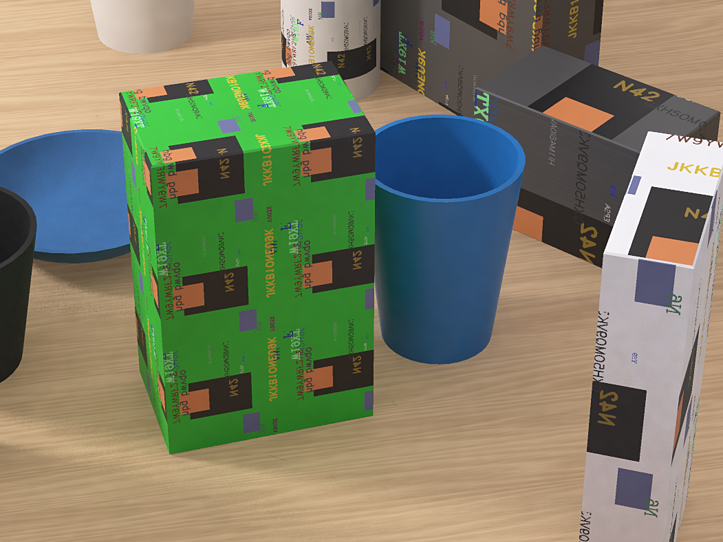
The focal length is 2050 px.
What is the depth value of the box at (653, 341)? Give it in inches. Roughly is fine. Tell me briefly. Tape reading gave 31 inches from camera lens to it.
The depth of the box at (653, 341) is 31 inches.
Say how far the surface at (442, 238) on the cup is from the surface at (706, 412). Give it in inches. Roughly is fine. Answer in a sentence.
As the crow flies, the surface at (442, 238) on the cup to the surface at (706, 412) is 6 inches.
